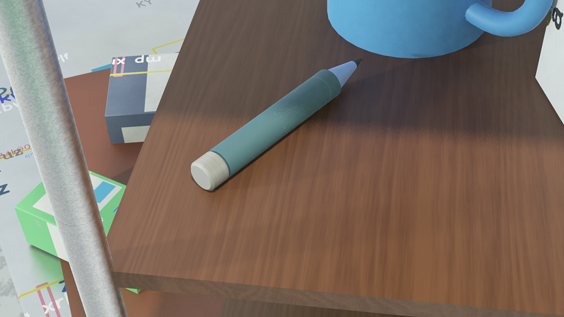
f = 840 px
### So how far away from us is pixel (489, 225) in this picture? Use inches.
Depth: 11.5in.

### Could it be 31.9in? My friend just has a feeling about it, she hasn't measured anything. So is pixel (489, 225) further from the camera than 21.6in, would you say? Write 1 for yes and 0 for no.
0

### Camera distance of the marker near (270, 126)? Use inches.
12.5in from the camera.

